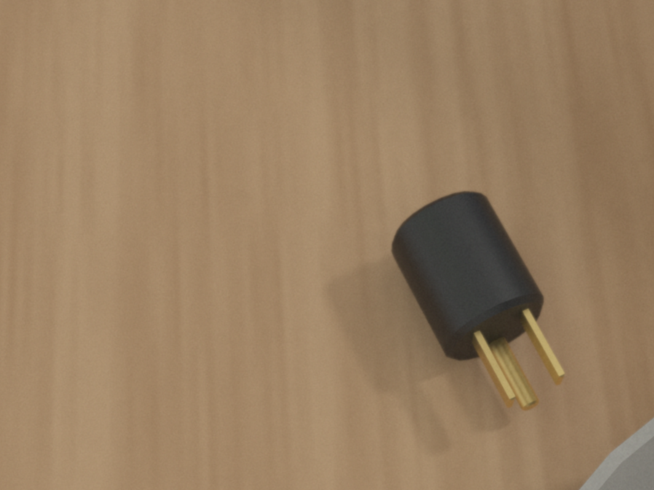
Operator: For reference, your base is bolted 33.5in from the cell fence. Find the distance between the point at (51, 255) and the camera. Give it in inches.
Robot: 14.4
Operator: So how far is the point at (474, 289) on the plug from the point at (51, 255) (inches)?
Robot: 4.4
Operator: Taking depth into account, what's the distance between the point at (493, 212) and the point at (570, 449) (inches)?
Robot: 2.4
